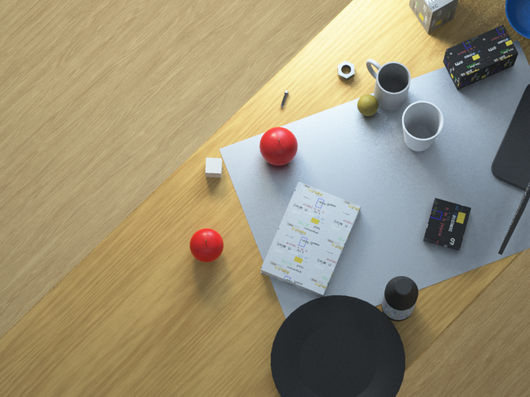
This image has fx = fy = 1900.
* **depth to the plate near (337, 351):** 3.6 metres
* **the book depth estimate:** 3.7 metres
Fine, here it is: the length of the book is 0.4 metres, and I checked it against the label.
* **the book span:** 0.4 metres
